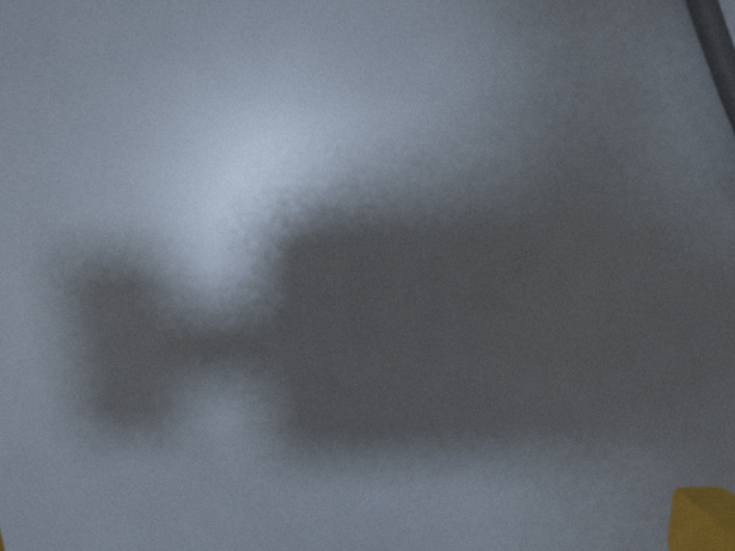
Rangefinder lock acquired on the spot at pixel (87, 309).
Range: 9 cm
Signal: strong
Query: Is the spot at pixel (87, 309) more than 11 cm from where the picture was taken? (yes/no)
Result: no
